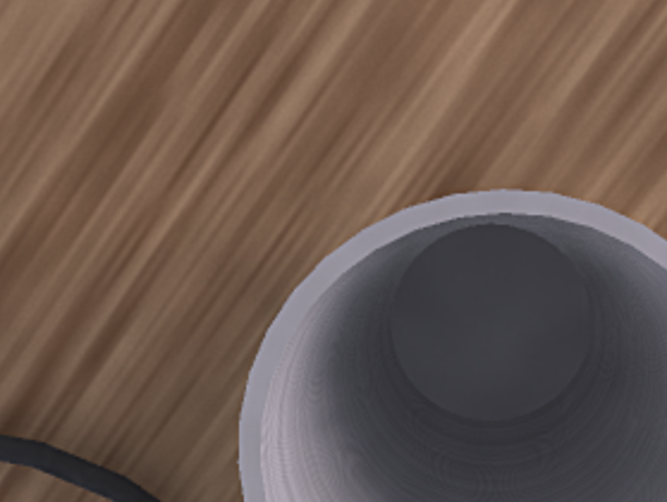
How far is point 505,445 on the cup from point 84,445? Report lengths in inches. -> Looks like 3.9 in.
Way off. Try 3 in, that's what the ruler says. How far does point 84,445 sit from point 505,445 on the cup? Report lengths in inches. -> Straight line: 3 in.
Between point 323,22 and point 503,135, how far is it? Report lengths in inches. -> I get 1.4 in.
